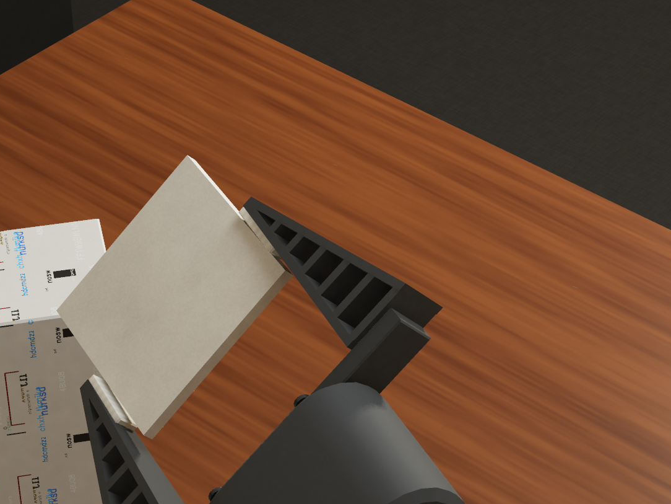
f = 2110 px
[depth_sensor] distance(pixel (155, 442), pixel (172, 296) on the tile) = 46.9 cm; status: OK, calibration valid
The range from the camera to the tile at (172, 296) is 74.6 cm.
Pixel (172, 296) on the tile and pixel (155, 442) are 46.9 cm apart.
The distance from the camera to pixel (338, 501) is 64.1 cm.
